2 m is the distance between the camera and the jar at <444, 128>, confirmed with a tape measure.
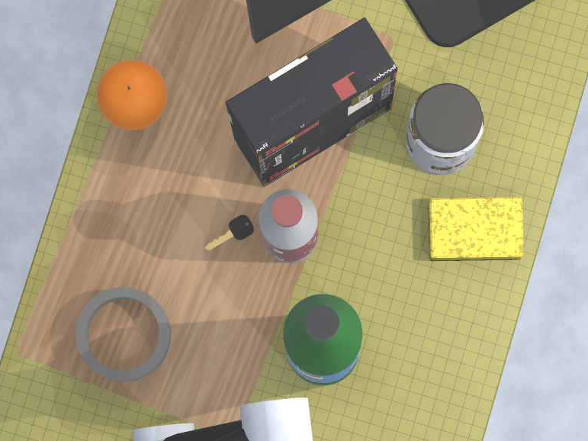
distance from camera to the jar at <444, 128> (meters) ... 2
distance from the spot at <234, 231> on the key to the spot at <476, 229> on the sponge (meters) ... 0.25
